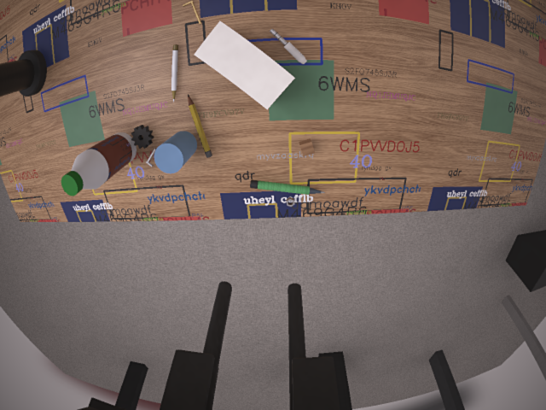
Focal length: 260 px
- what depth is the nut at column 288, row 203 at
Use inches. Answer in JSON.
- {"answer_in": 17}
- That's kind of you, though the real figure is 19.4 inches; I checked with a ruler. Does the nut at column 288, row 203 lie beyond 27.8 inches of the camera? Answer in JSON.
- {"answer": false}
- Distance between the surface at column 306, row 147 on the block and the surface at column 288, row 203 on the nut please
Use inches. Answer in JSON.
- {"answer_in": 4.7}
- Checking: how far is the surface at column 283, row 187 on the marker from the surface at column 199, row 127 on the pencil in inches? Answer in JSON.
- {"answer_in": 7.1}
